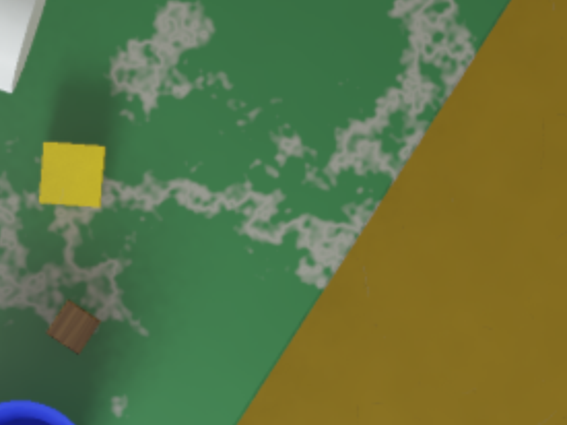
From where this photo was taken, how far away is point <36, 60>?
About 1600 mm.
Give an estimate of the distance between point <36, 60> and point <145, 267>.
About 135 mm.
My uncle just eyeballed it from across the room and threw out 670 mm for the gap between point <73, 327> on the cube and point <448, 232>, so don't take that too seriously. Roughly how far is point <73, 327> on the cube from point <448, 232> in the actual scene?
About 709 mm.
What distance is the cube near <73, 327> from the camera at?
About 1578 mm.
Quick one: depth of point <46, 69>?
About 1600 mm.
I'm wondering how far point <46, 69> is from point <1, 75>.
About 440 mm.
